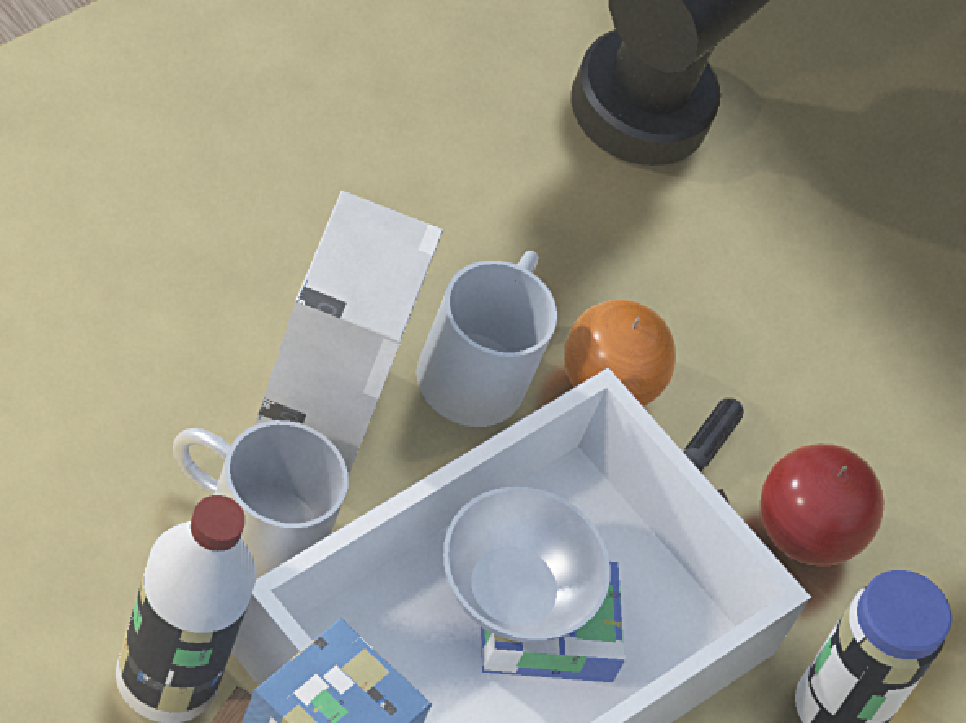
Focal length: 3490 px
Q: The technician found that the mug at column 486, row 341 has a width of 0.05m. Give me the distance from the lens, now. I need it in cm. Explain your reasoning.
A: Physical size: about 5.0 cm, as given
Opposite edges: (436, 313), (541, 355)
Size in pixels = sqrt((541 - 436)^2 + (355 - 313)^2) = 113 px
Distance = focal length * physical size / size in pixels = 3490 * 5.0 / 113 = 154.4 cm
